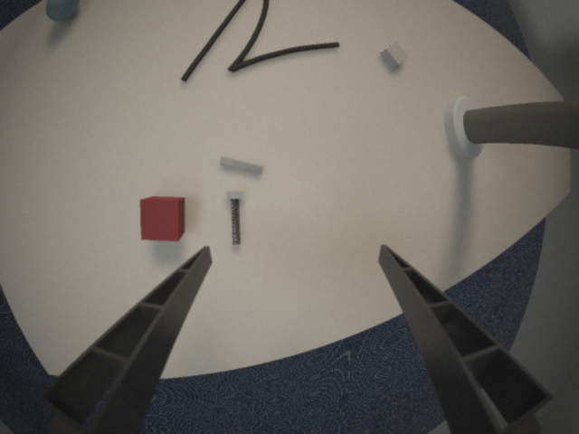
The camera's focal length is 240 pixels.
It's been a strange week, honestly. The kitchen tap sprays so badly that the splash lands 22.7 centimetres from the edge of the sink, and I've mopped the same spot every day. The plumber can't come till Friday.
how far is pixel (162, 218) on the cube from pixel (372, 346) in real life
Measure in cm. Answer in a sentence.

My estimate is 163 centimetres.

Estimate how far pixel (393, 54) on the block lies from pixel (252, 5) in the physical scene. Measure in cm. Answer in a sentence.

My estimate is 16.3 centimetres.

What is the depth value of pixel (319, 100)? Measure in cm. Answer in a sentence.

That's 20.8 centimetres.

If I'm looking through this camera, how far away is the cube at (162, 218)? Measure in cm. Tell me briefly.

About 16 centimetres from the camera.

